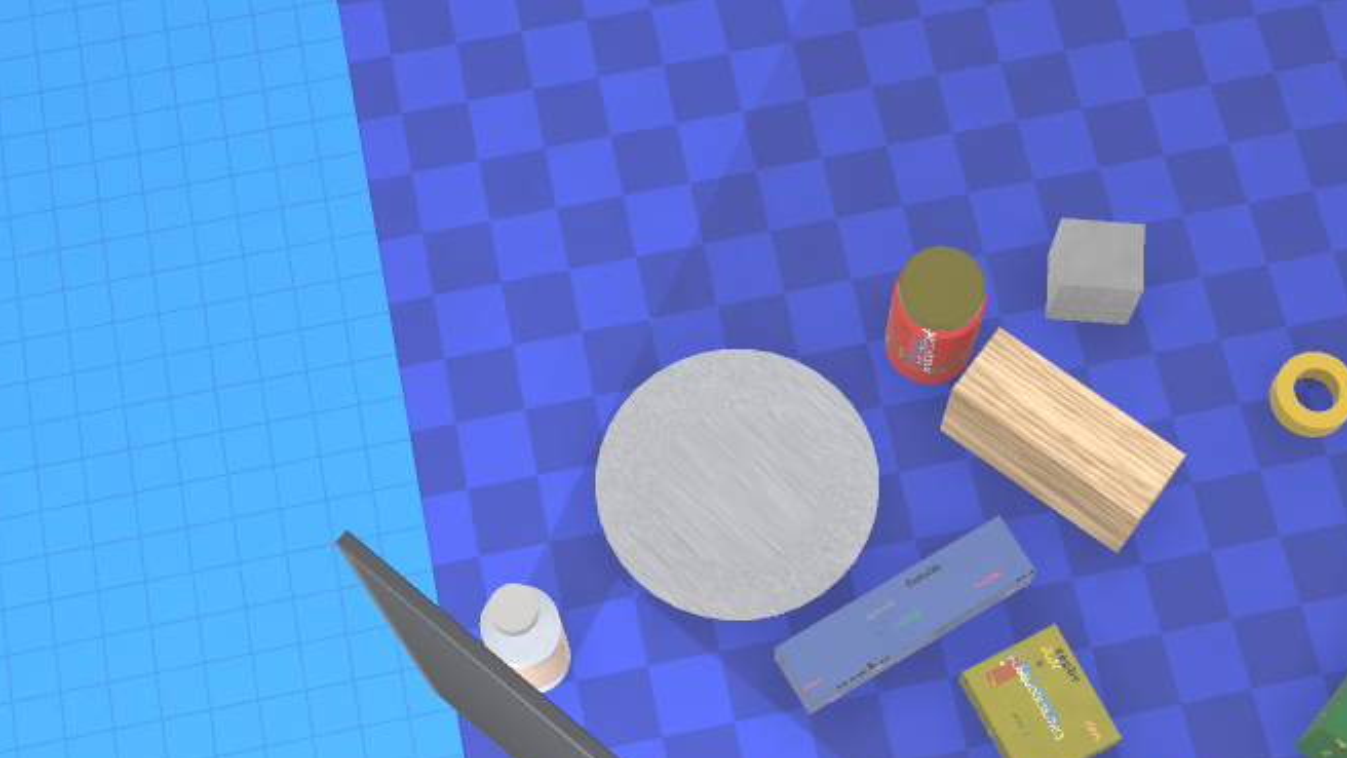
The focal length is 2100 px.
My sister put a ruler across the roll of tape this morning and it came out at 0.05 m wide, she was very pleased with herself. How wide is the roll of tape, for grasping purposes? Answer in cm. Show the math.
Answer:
Real size = 5.0 cm (given)
No estimate is needed, so the answer is 5.0 cm.
